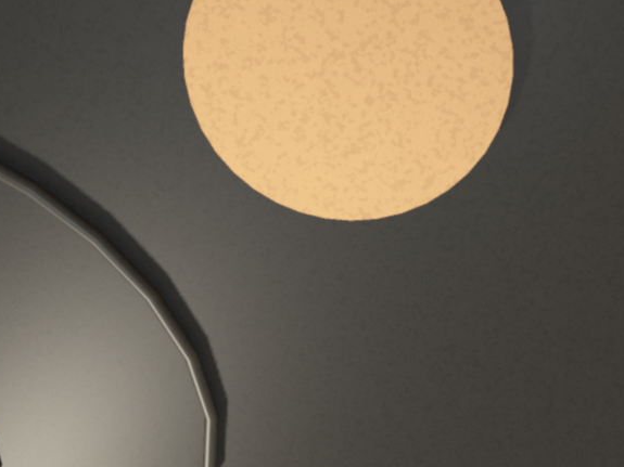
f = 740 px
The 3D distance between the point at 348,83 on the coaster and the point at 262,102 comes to 2.5 cm.
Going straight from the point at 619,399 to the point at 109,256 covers 17.7 cm.
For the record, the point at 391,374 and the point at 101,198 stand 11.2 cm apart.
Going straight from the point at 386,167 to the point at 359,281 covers 4.3 cm.
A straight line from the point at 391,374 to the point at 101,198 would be 11.2 cm long.
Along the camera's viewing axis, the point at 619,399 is 24.9 cm out.
